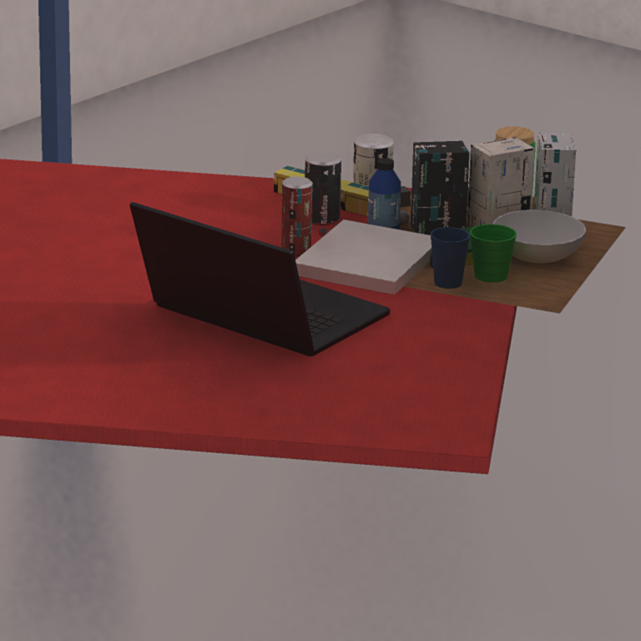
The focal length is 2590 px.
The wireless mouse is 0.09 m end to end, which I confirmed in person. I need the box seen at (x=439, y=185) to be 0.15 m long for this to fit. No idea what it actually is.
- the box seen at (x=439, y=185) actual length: 0.16 m
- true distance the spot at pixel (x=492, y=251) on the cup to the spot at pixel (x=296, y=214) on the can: 0.35 m
